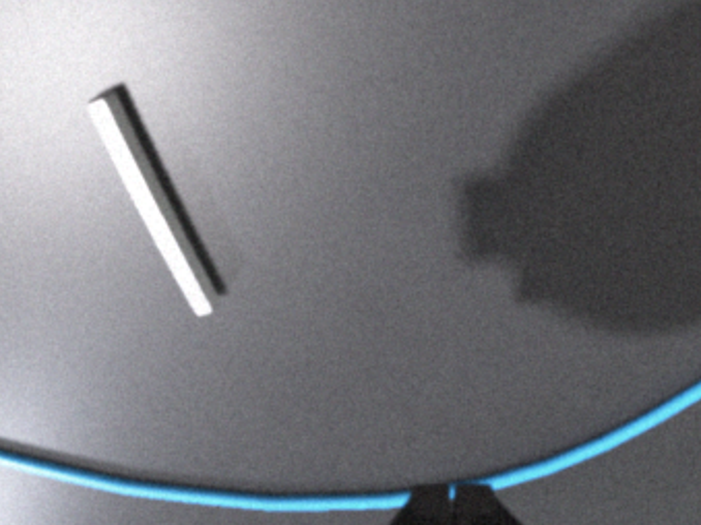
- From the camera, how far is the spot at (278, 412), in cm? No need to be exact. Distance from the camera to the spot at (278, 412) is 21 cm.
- 21 cm.
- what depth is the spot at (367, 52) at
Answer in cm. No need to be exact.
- 15 cm.
